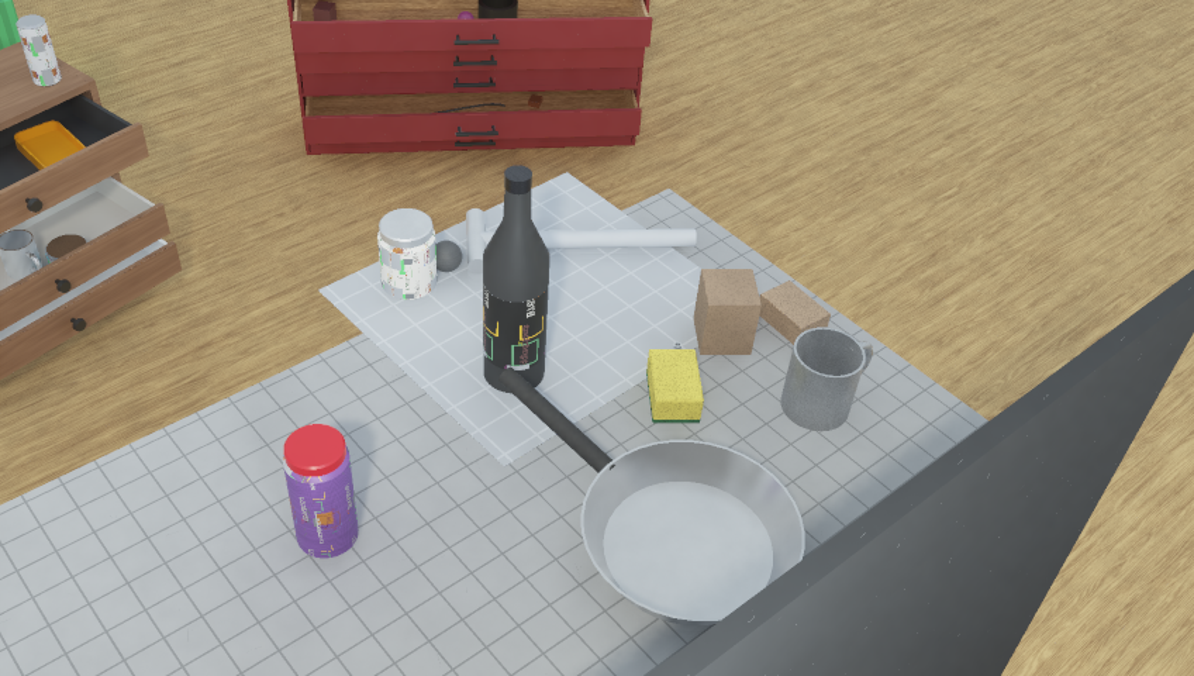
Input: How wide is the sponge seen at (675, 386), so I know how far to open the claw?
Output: Approximately 2.5 inches
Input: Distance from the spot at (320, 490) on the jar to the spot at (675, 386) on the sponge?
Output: Approximately 17.7 inches
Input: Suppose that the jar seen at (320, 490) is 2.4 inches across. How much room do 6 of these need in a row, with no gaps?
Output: 14.4 inches
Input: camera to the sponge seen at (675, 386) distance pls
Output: Approximately 55.3 inches
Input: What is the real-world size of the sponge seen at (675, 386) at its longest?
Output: Approximately 3.6 inches
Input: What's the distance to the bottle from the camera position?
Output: Approximately 52 inches
